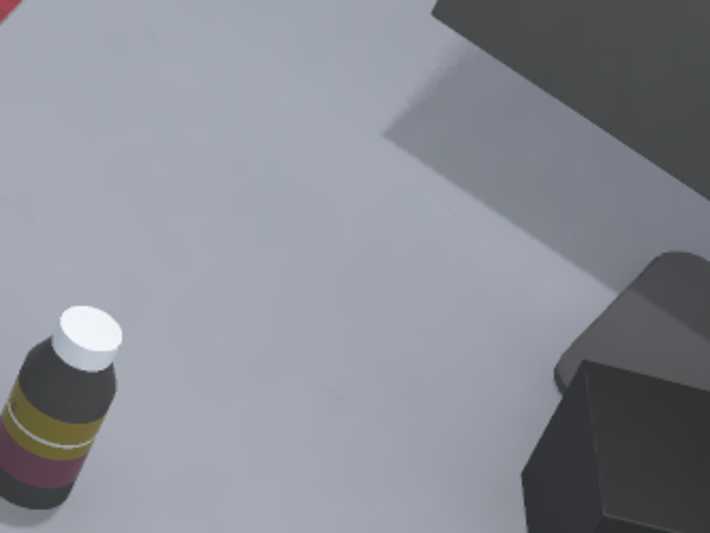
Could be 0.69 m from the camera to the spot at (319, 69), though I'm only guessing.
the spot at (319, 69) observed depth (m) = 2.41
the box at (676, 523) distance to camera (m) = 2.09
